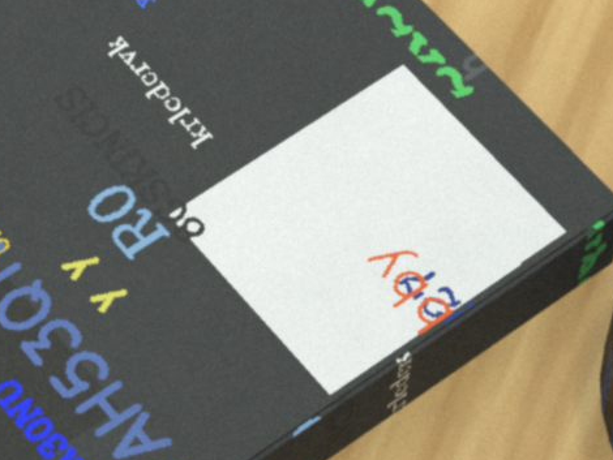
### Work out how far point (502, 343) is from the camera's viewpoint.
It's about 60.7 centimeters away.

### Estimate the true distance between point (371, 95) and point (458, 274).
Estimated: 4.6 centimeters.

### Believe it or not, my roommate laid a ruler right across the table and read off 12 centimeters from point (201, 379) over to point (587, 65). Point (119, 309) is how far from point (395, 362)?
Straight line: 5.3 centimeters.

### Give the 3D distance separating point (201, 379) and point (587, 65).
The answer is 12 centimeters.

